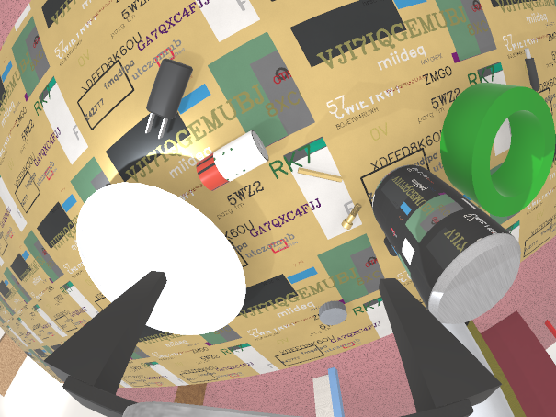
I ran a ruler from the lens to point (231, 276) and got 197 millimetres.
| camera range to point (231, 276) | 197 millimetres |
